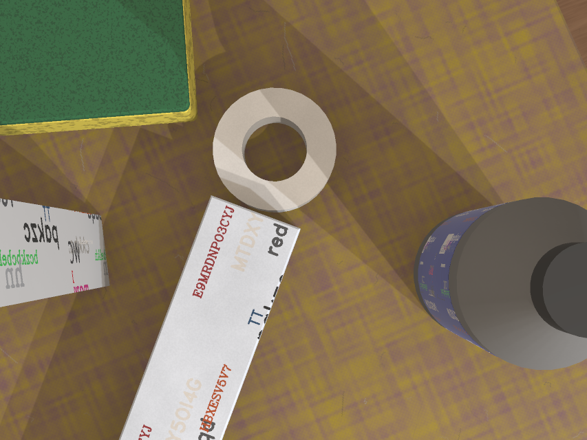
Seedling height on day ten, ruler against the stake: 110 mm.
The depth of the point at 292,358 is 389 mm.
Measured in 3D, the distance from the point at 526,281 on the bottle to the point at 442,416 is 154 mm.
